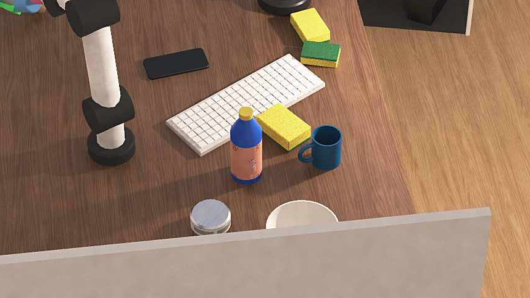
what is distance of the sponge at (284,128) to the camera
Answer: 11.8 feet.
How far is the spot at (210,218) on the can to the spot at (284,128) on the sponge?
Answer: 1 foot.
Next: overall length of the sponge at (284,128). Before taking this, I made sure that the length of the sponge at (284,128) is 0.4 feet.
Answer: 0.4 feet.
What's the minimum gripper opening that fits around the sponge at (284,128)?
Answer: 0.3 feet.
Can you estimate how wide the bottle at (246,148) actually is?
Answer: 0.2 feet.
